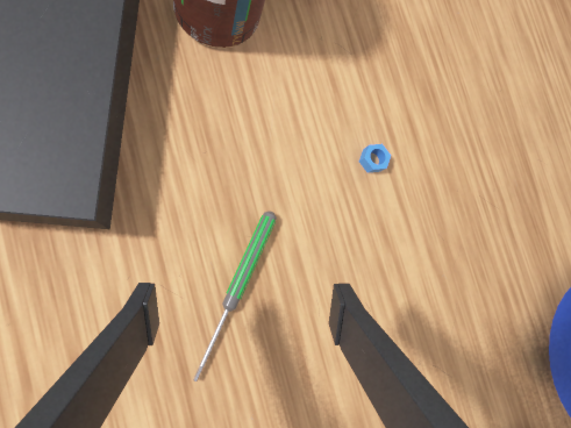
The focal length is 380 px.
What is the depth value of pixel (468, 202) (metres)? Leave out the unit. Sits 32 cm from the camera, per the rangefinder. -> 0.32
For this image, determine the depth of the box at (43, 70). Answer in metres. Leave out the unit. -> 0.211
